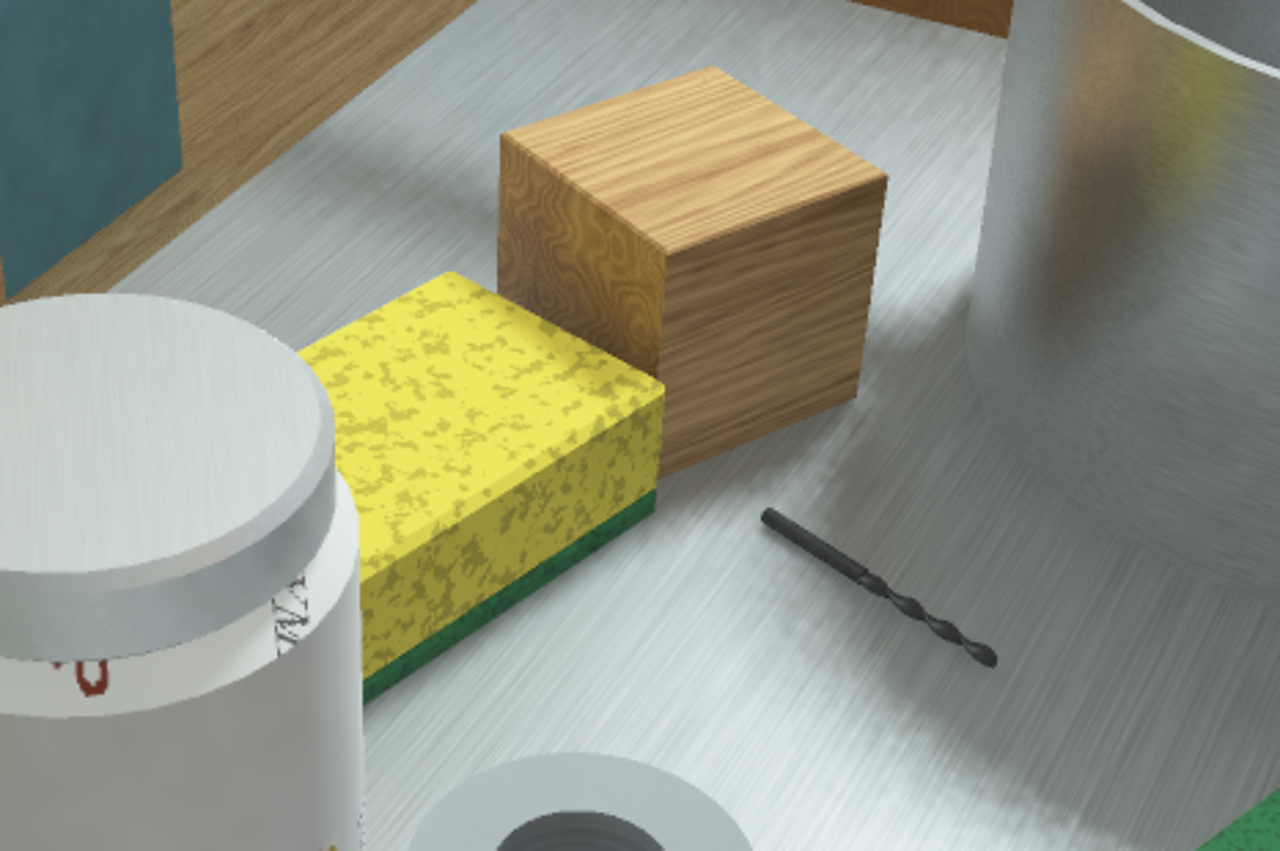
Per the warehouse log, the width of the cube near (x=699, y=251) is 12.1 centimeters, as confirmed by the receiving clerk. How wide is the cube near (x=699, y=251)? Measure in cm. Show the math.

True span = 12.1 cm (from the question)
Answer: 12.1 cm
